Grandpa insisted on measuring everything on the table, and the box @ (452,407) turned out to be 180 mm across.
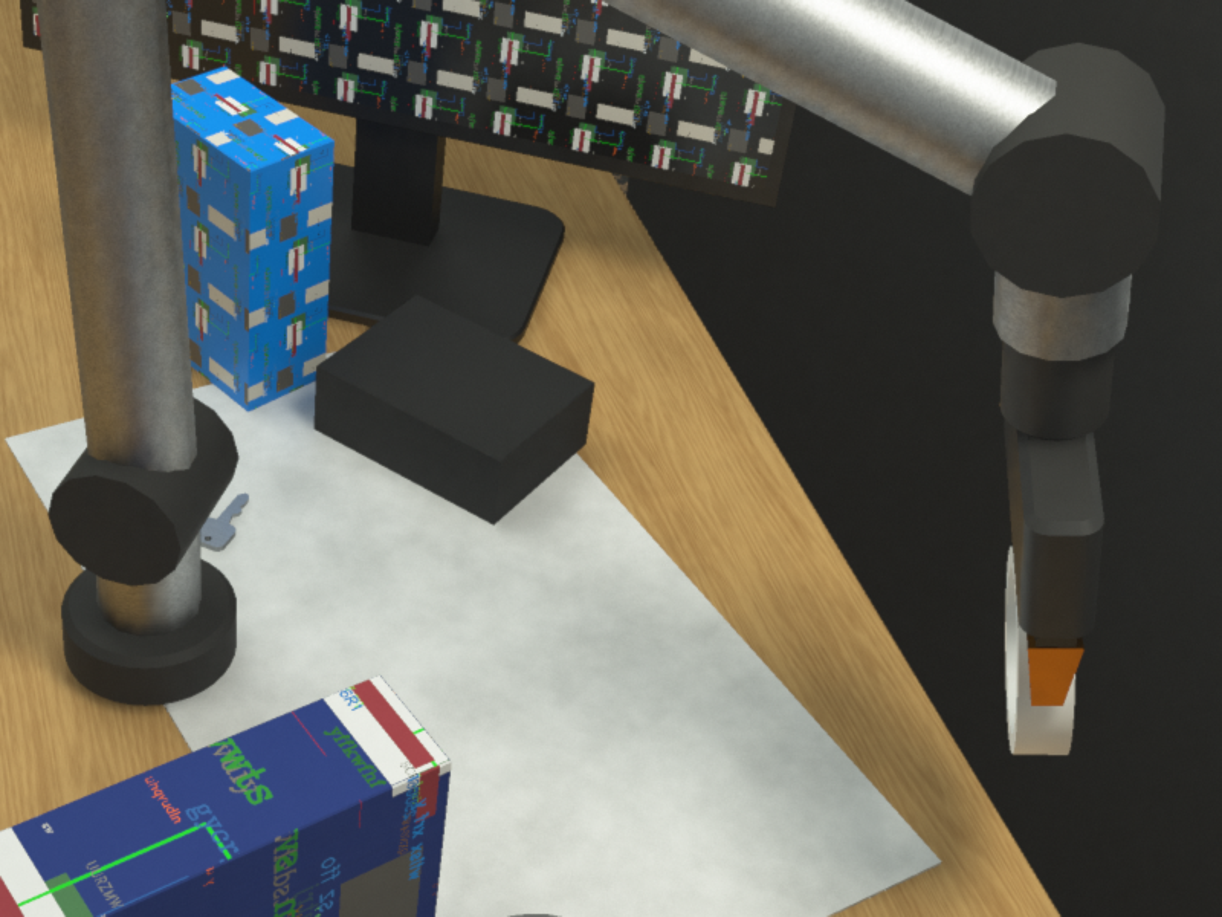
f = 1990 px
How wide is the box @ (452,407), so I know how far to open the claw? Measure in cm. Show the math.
Physical span ≈ 18.0 cm (given)
Answer: 18.0 cm
